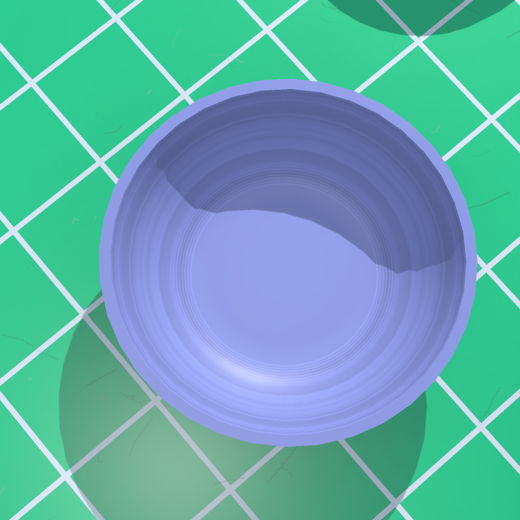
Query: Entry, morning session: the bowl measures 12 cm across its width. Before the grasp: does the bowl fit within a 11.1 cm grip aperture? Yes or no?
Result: no
